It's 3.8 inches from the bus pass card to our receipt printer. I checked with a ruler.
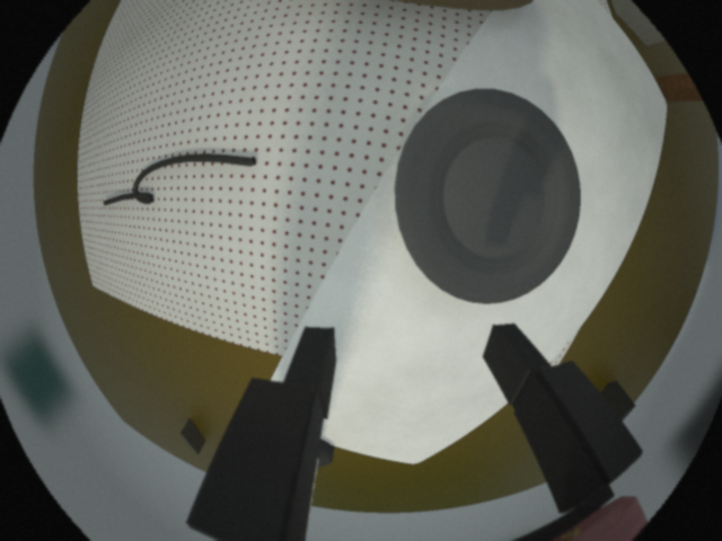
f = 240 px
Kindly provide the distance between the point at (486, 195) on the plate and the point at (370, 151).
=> 3.3 inches
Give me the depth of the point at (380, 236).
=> 6.3 inches
